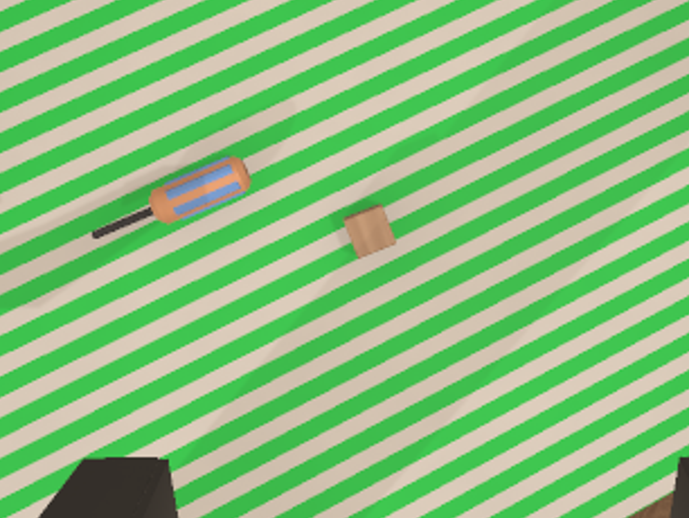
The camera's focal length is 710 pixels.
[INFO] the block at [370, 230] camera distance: 13.8 inches.
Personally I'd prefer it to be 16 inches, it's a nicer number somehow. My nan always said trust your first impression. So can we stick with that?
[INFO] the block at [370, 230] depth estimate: 13.8 inches.
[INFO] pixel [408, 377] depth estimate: 15 inches.
